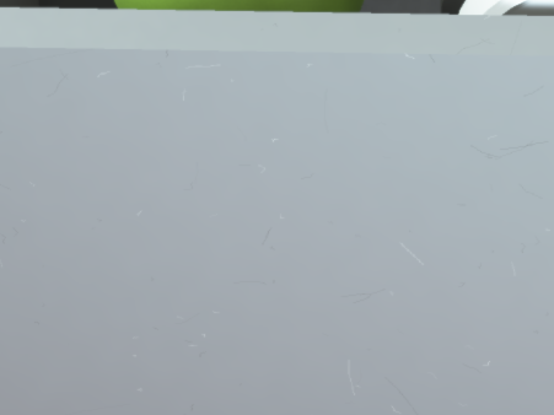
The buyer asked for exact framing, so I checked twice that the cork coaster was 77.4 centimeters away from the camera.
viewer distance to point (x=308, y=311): 49.9 centimeters
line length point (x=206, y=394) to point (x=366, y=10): 11 centimeters
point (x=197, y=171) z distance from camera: 46.7 centimeters
